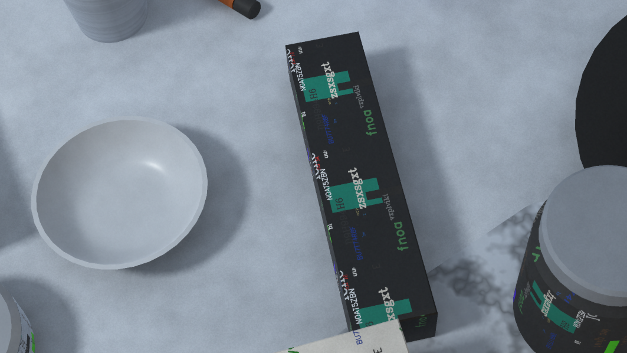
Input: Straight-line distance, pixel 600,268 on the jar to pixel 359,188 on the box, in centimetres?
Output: The distance is about 15.8 cm.
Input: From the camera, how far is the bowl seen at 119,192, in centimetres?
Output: I'd say 64.8 cm.
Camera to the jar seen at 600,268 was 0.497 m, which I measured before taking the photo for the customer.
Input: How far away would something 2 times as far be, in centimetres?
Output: It works out to 99.4 cm.
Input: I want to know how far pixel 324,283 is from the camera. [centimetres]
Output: That's 61.6 cm.
